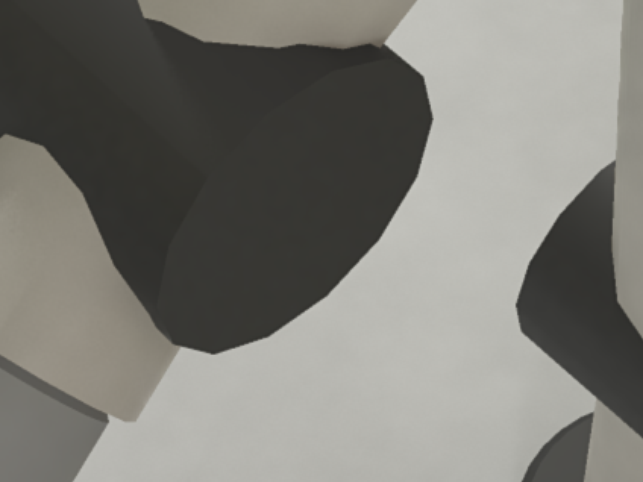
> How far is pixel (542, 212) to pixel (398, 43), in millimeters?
106 millimetres
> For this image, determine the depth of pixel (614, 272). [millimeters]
818 millimetres
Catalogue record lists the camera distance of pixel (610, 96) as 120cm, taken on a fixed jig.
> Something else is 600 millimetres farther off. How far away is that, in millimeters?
1800 millimetres
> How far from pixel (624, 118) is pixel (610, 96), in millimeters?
389 millimetres
